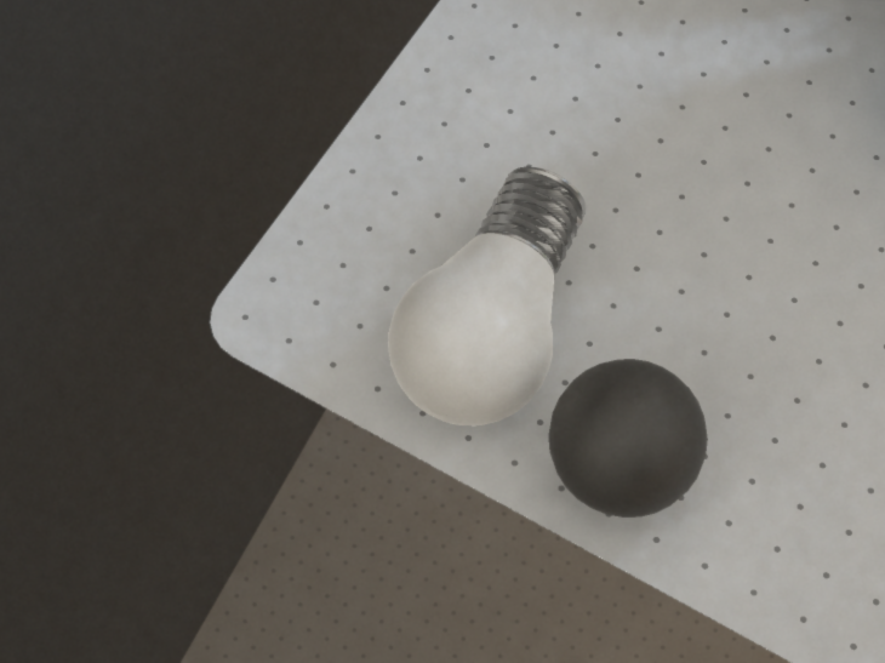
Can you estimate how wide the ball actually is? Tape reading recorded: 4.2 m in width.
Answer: It looks closer to 0.042 m, so I'd double-check that 4.2 m.
